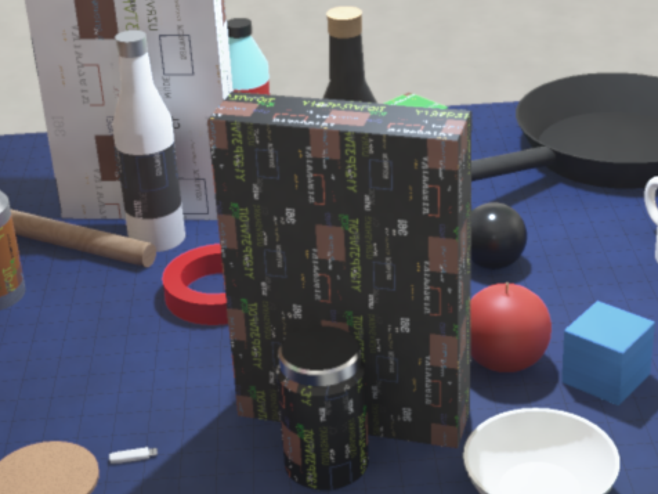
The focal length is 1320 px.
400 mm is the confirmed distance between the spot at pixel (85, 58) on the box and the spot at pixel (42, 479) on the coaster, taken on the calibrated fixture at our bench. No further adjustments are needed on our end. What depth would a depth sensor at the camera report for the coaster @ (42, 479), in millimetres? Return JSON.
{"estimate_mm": 920}
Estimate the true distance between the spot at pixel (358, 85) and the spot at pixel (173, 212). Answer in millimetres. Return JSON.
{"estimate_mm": 266}
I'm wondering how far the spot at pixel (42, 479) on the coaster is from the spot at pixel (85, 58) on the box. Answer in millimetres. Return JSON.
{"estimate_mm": 400}
